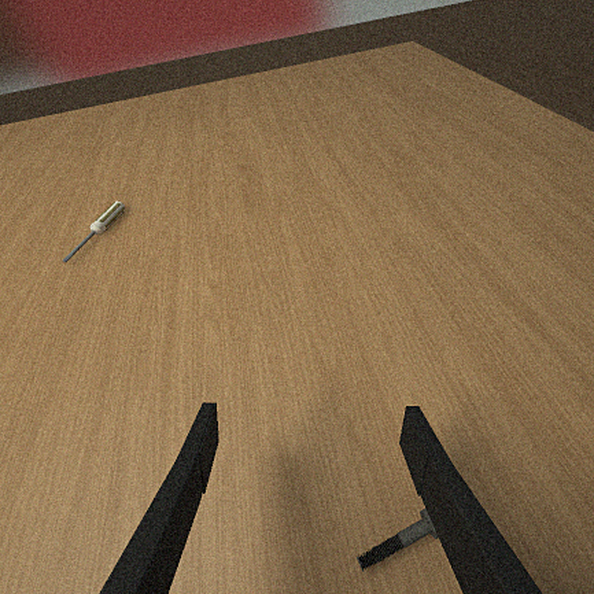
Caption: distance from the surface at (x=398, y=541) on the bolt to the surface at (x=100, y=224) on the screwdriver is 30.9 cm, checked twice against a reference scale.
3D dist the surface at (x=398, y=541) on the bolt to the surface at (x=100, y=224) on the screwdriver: 30.9 cm
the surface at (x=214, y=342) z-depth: 20.8 cm
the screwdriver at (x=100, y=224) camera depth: 29.6 cm
